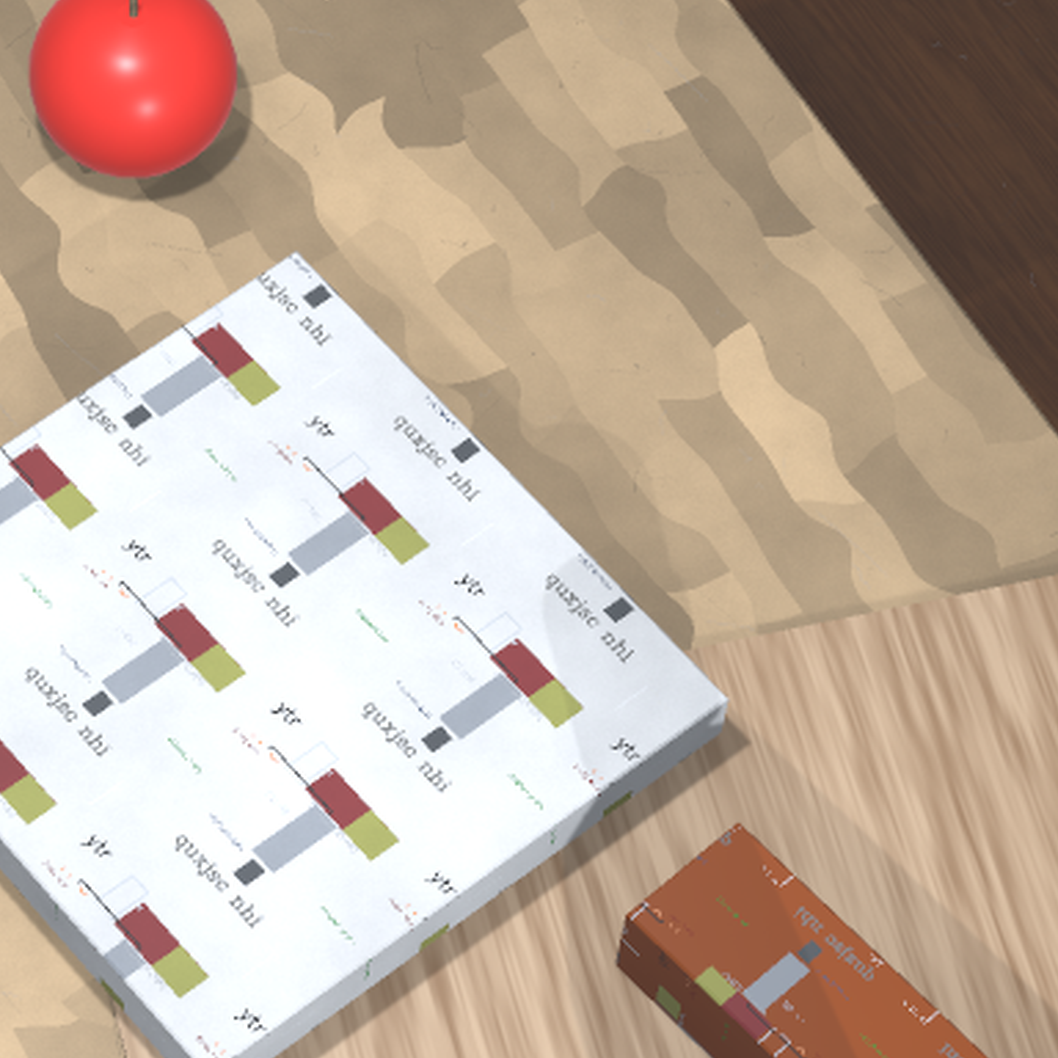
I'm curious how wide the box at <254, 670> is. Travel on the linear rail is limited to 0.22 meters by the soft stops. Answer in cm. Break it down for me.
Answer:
Distance from the camera ≈ 140.3 cm
Edges: (6, 876), (490, 454)
Span in pixels = √((490 - 6)² + (876 - 454)²) = 642 px
Focal length ≈ 4750 px
Actual span = distance from the camera · span in pixels / focal length = 140.3 · 642 / 4750 = 19.0 cm
